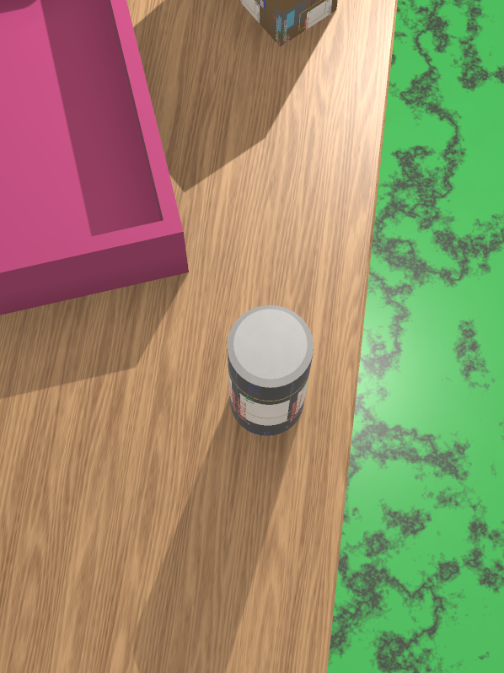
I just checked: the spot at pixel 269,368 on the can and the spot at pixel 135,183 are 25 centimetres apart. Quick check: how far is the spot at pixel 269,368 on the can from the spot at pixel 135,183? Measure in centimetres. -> It comes to 25 centimeters.
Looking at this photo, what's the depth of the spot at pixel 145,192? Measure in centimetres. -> That's 85.3 centimeters.
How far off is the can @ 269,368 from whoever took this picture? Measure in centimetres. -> The depth is 67.2 centimeters.
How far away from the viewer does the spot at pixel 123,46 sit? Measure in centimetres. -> It's 81.1 centimeters away.
